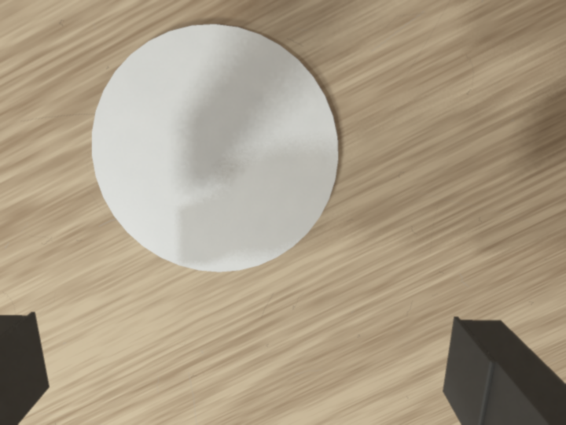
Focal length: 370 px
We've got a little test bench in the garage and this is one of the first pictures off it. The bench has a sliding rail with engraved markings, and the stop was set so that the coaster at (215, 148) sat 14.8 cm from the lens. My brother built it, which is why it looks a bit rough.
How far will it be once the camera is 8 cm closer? 6.8 cm
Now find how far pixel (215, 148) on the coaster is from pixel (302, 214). approximately 4.5 cm
